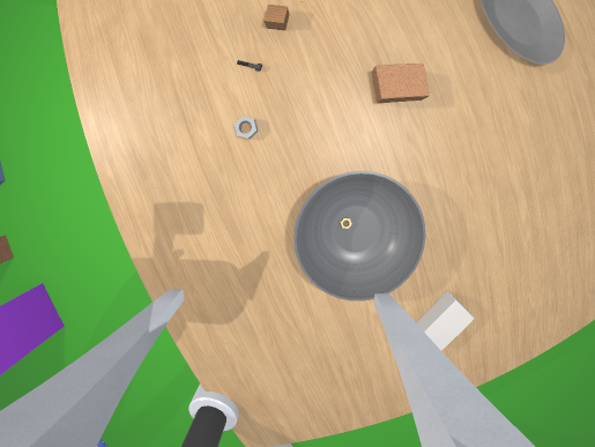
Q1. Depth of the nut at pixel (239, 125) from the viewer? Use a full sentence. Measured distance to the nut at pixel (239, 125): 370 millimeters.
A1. The camera sees the nut at pixel (239, 125) at a depth of 370 millimeters.

